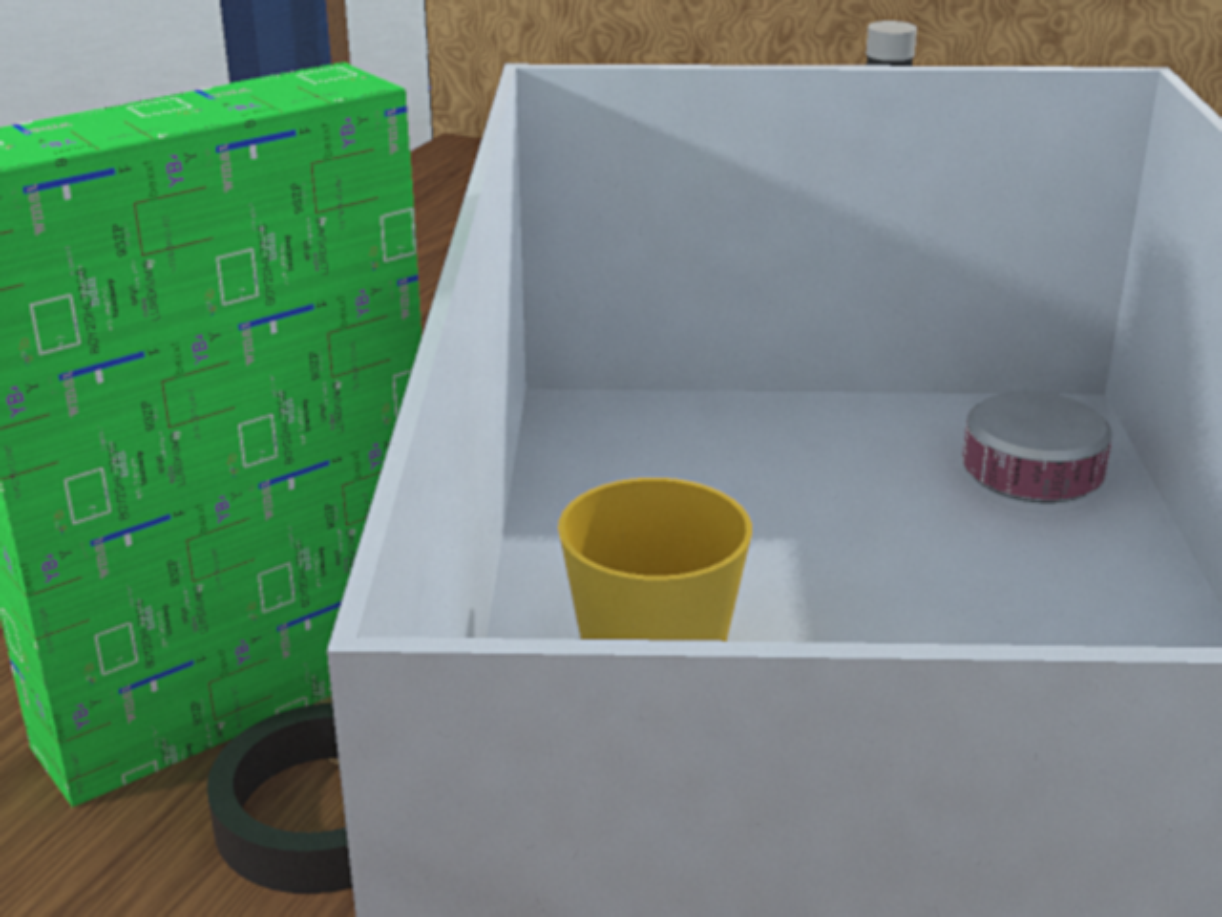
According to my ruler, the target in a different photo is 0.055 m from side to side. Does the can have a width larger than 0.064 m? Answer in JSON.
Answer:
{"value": true}
